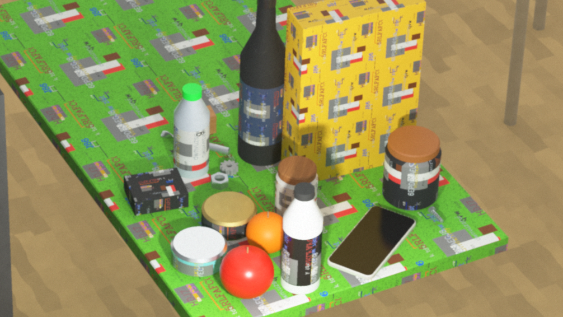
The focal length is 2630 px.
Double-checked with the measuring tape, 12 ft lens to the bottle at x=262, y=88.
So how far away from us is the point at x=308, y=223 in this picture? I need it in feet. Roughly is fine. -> 11 ft.
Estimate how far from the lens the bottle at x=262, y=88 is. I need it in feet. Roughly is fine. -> The stated value is 12 ft.
